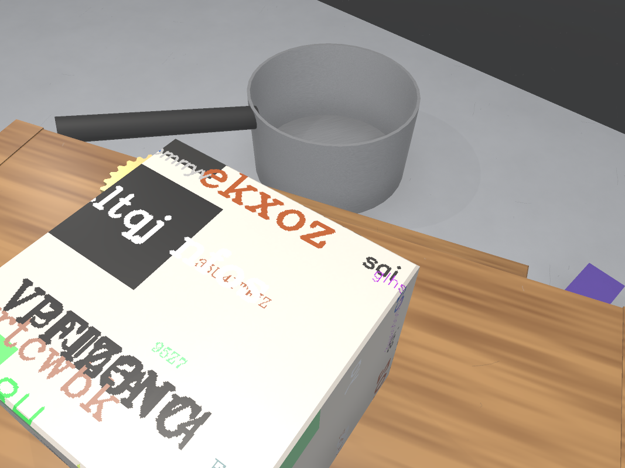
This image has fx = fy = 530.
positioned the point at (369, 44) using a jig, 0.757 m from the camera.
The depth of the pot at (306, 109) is 0.633 m.
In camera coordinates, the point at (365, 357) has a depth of 0.125 m.
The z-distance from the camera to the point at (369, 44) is 0.757 m.
